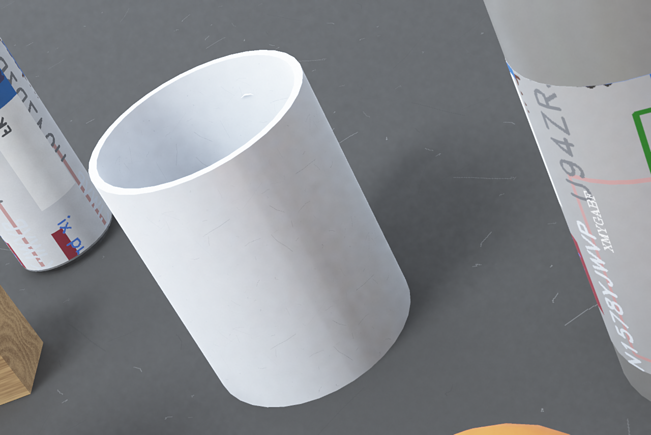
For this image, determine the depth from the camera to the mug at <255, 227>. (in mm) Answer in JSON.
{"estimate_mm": 380}

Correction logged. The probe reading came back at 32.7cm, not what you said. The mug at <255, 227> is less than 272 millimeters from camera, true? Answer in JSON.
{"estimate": false}

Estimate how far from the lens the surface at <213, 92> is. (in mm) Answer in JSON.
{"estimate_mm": 378}

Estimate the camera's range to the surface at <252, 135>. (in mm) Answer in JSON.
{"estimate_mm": 387}

